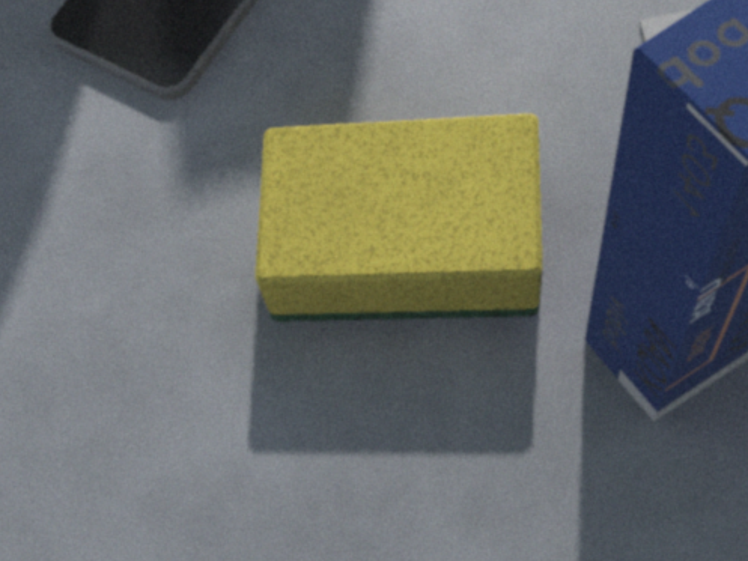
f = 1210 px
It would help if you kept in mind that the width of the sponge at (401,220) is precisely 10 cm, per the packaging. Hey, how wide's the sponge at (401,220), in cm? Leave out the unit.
10

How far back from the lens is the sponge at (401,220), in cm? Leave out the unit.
43.5

